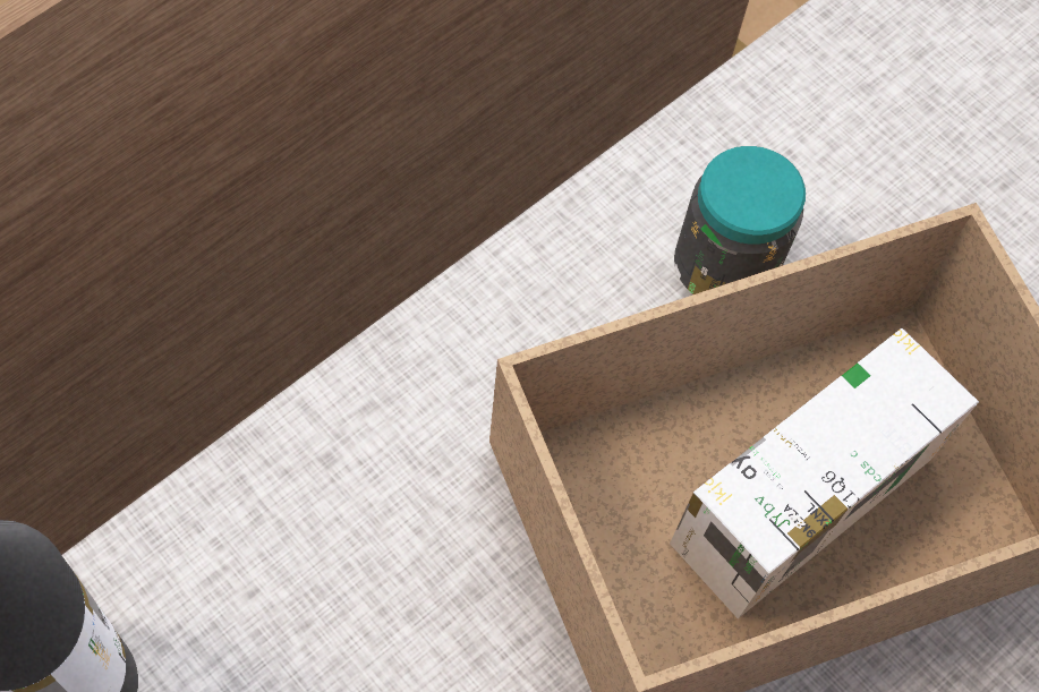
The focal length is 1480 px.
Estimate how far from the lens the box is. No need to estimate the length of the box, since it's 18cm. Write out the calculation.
Physical size ≈ 18.0 cm (given)
Endpoints: (695, 571), (942, 368)
Size in pixels = √((942 - 695)² + (571 - 368)²) = 320 px
Distance = focal length × physical size / size in pixels = 1480 × 18.0 / 320 = 83.2 cm
